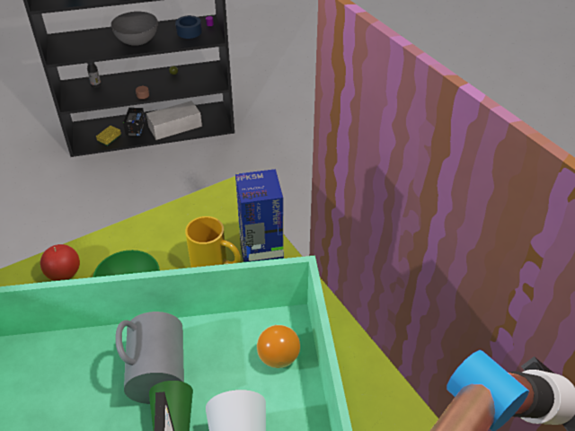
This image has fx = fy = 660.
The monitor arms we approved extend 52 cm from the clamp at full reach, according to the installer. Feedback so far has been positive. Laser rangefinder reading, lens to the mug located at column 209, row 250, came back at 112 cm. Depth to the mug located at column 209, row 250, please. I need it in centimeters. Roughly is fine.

112 cm

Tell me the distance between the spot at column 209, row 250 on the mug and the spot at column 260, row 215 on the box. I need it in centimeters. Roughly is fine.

12 cm

